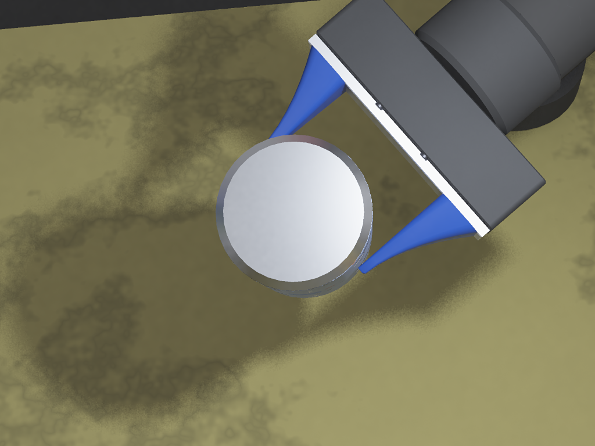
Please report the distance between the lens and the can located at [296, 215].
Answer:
614 mm
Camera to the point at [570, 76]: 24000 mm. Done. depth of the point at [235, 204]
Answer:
616 mm
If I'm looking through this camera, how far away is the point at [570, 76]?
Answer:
24000 mm can't be right. It looks like about 954 mm.
